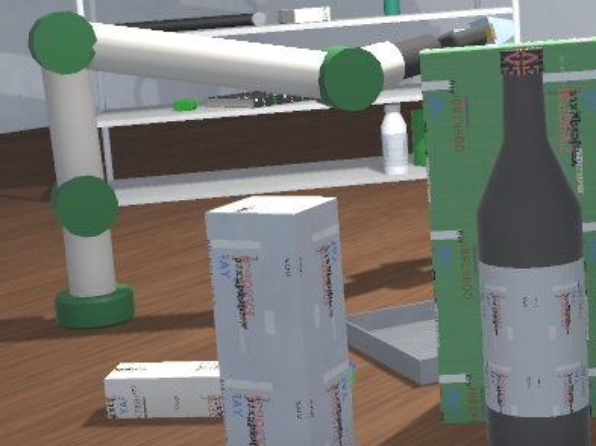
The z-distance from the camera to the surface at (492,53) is 934 mm.
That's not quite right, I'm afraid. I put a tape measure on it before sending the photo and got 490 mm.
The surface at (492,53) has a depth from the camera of 490 mm.
